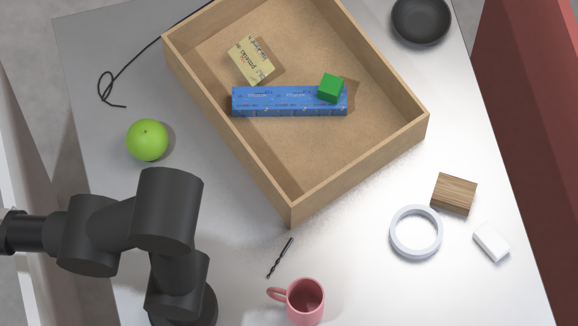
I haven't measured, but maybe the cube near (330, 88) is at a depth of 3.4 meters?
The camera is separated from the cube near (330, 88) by 2.8 meters.
